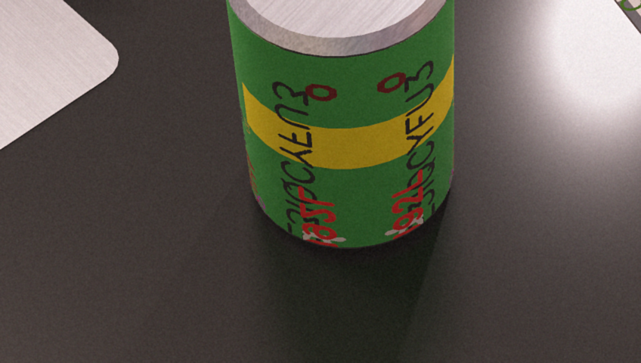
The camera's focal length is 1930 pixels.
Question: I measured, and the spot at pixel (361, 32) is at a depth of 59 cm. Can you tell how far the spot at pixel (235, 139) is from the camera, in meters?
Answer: 0.708 meters

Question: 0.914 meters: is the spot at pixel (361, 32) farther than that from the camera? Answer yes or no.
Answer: no

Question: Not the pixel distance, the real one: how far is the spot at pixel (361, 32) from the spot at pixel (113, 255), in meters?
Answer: 0.143 meters

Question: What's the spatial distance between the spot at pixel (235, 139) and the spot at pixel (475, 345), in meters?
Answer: 0.125 meters

